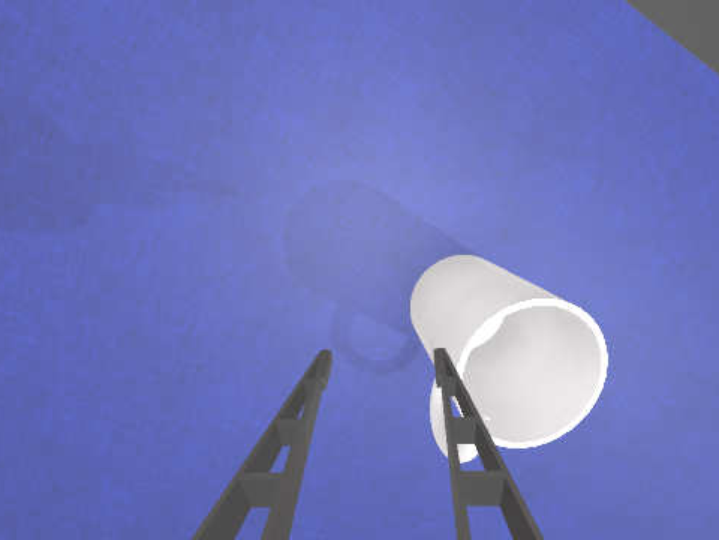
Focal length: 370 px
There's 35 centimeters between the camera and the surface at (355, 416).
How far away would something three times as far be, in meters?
1.05 meters

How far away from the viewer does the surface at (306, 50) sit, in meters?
about 0.279 meters

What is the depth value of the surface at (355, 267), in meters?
about 0.318 meters

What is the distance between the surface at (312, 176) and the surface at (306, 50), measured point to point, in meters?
about 0.09 meters

